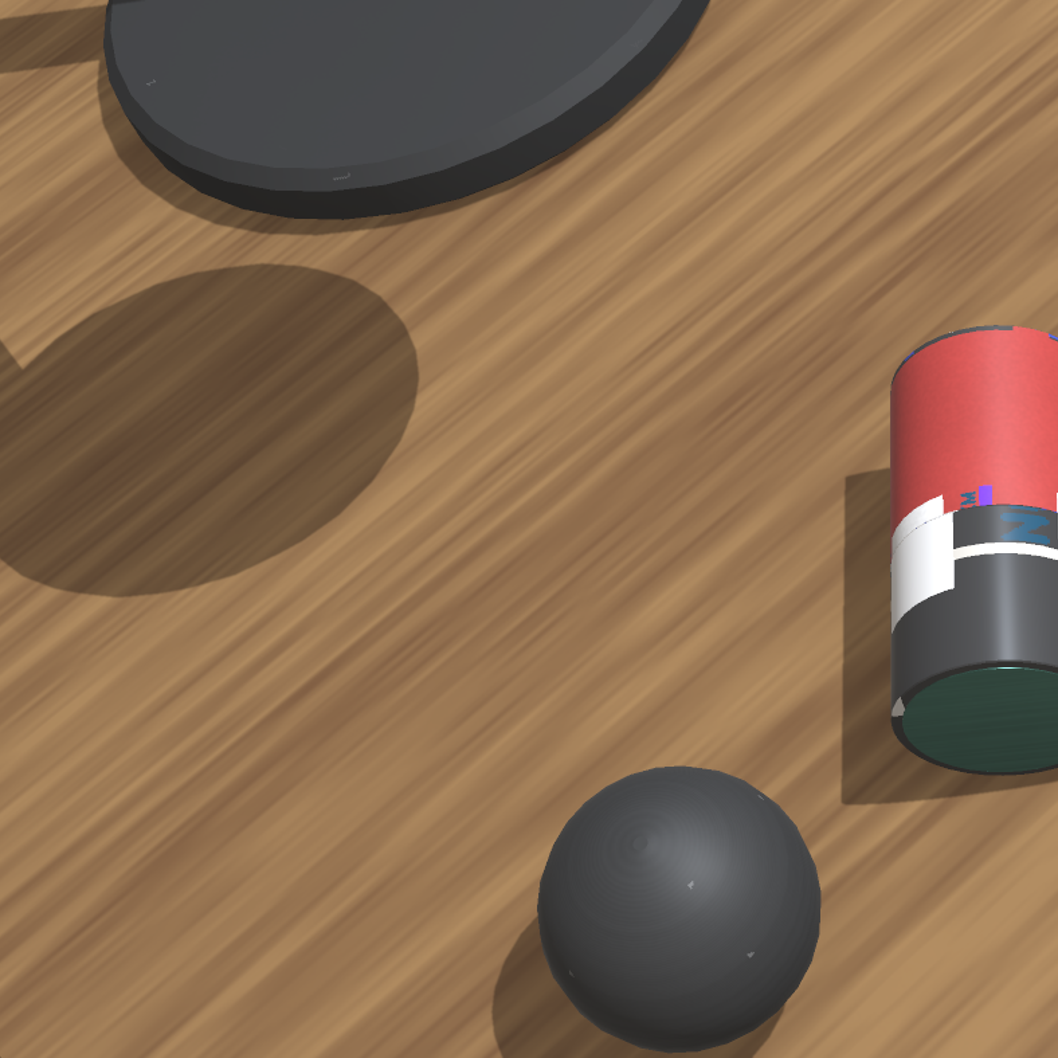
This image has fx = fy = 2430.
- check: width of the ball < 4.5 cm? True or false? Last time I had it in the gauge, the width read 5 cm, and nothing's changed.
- false
